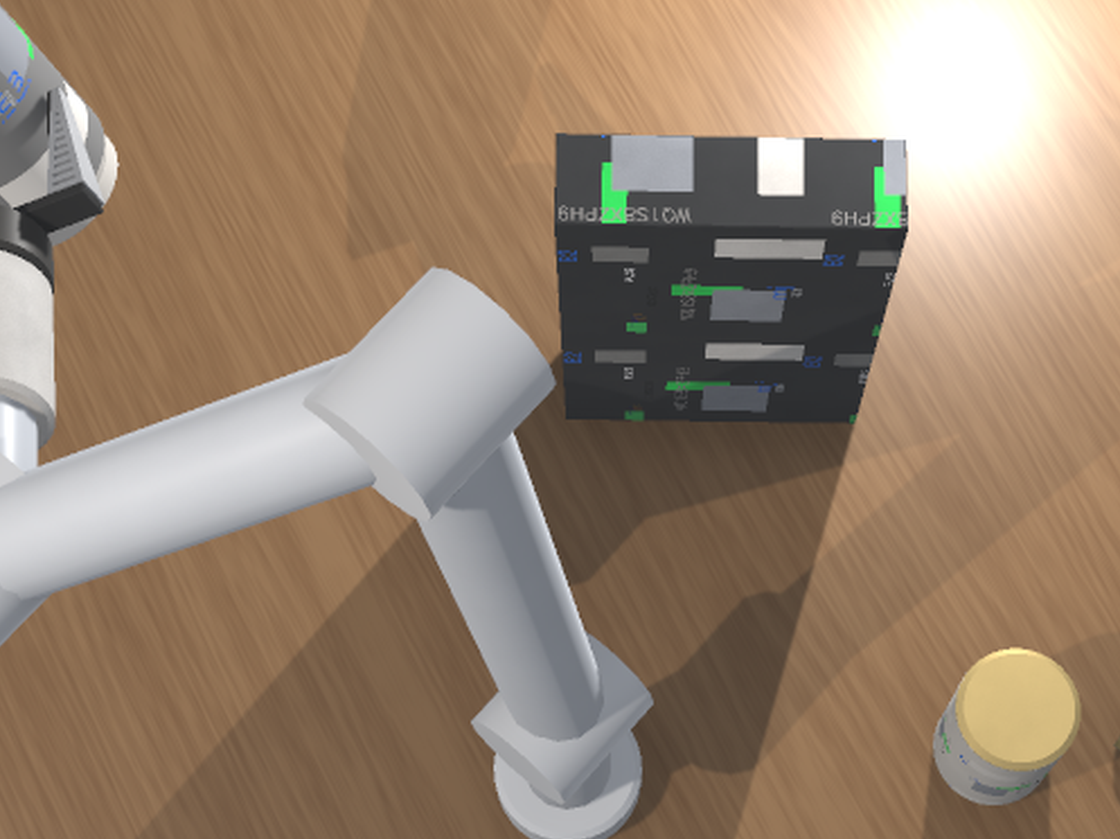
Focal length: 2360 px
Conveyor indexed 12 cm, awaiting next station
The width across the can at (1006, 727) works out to 7 cm.
